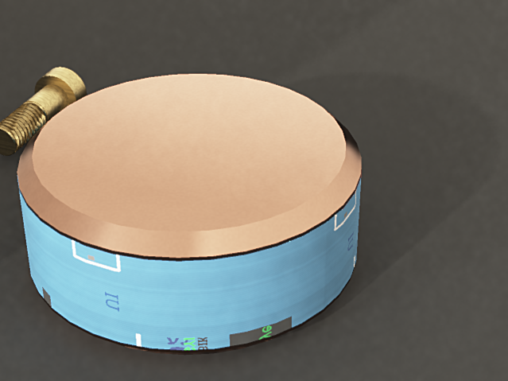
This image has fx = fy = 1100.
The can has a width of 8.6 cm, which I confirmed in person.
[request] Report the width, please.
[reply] 8.6 cm.
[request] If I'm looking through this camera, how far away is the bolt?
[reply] 36 cm.
